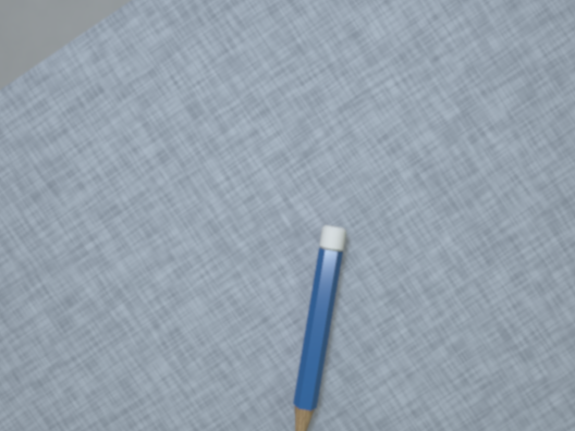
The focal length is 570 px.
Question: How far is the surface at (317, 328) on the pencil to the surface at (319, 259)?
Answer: 1 inch

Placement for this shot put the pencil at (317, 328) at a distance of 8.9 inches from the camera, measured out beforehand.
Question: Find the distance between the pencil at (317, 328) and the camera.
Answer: 8.9 inches

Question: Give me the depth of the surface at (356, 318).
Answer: 9.2 inches

